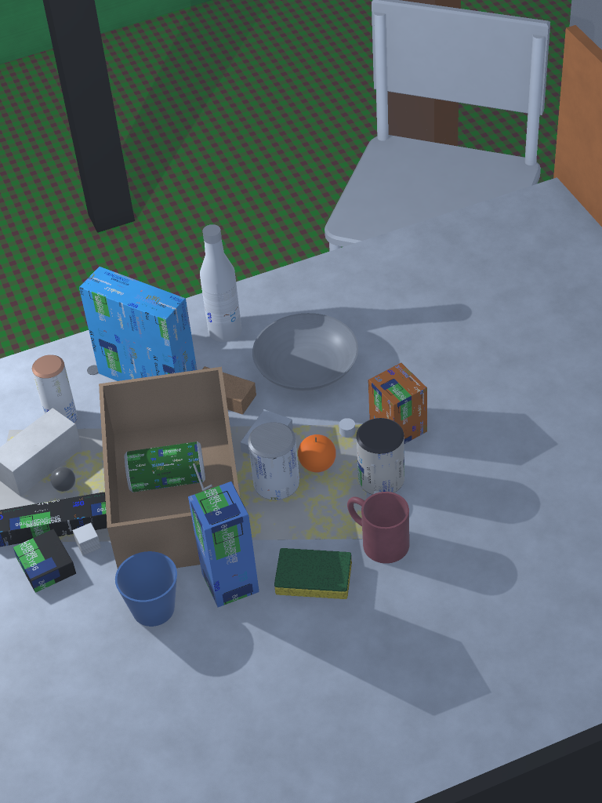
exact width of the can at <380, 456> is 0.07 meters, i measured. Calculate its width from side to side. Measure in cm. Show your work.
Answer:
True size = 7.0 cm (given)
There's nothing to calculate: the width is 7.0 cm.
